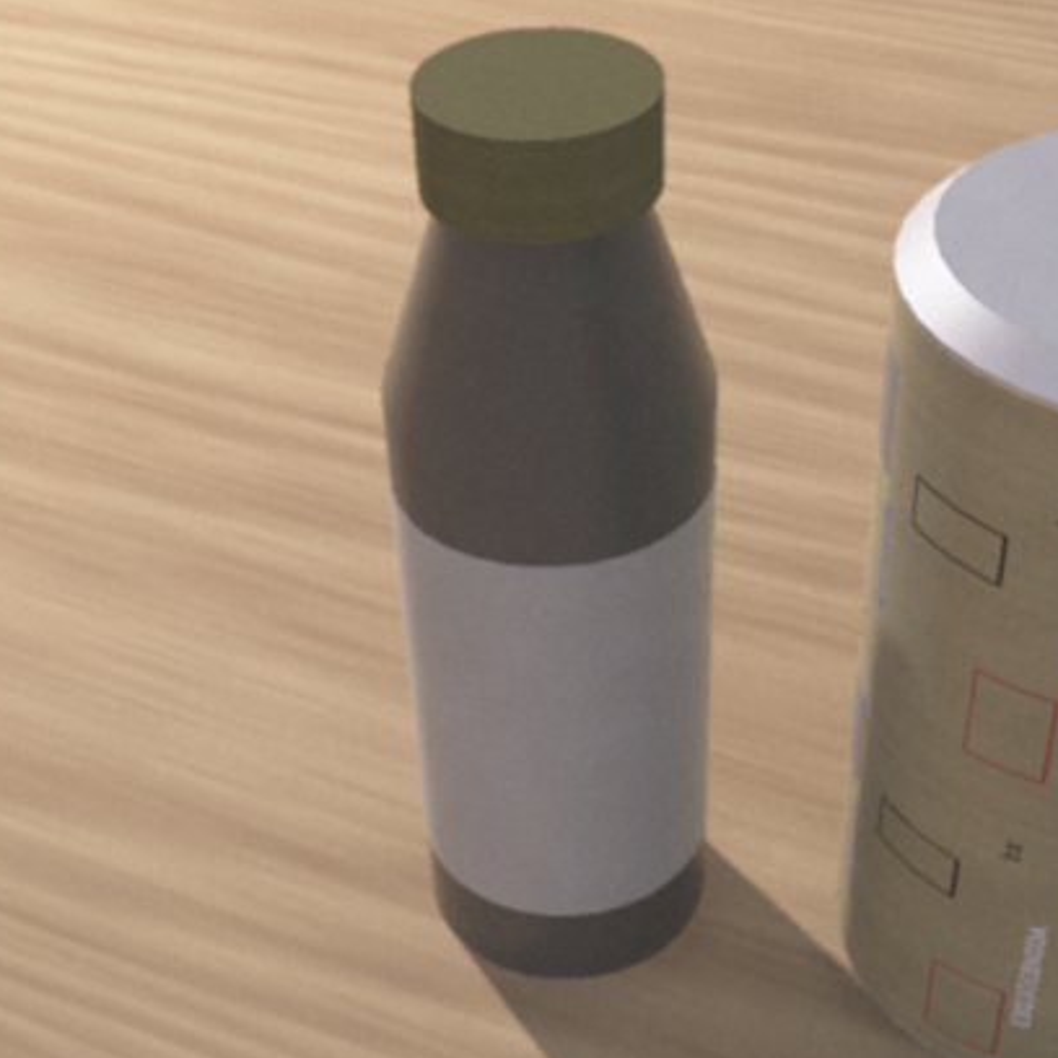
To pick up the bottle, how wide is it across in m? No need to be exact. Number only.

0.04

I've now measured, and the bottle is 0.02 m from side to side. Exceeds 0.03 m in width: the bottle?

No

